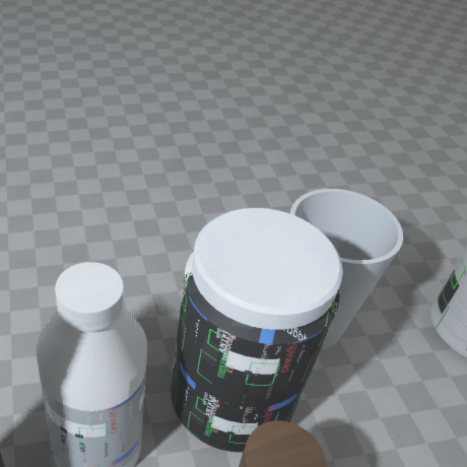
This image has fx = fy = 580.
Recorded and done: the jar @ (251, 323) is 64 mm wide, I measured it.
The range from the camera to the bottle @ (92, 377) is 226 mm.
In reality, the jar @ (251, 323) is 64 mm wide.
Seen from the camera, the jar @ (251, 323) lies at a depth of 231 mm.
